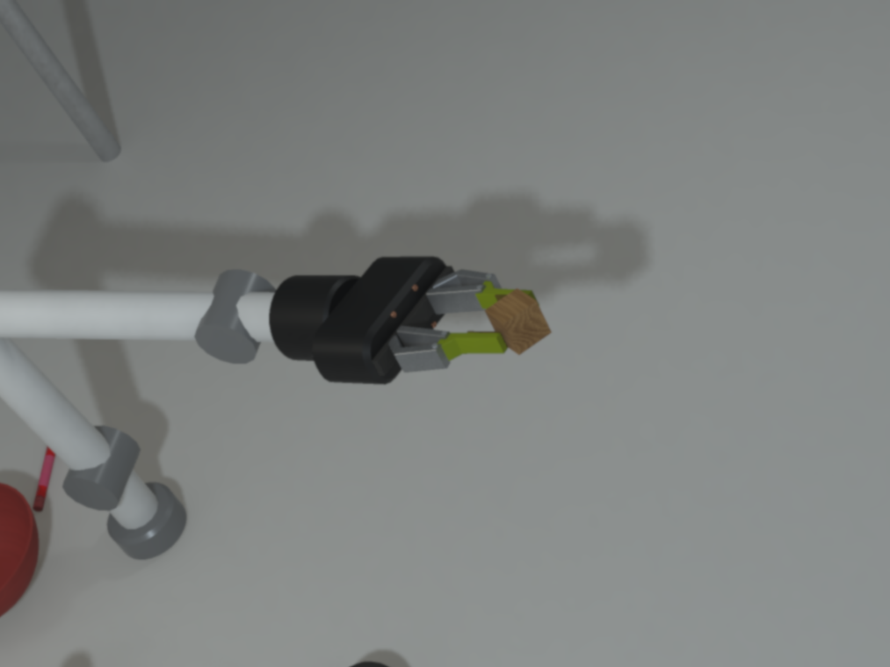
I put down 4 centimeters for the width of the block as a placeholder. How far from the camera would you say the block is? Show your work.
Physical size ≈ 3.6 cm
Endpoints: (501, 333), (539, 307)
Size in the image = √((539 − 501)² + (333 − 307)²) = 46 px
Focal length ≈ 2200 px
Depth = focal length × physical size ÷ size in the image = 2200 × 3.6 ÷ 46 = 172.2 cm
